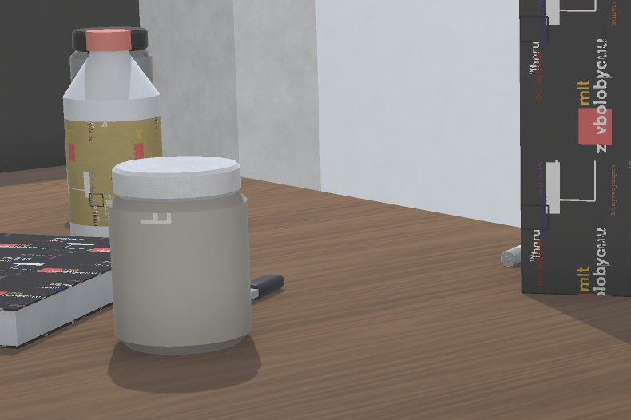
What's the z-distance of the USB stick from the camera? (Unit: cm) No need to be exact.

111 centimeters

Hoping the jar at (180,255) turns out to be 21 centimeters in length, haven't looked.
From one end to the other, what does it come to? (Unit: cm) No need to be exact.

11 centimeters

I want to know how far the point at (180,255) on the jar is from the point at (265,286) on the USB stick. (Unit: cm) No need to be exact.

15 centimeters

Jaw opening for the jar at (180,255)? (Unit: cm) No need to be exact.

7 centimeters

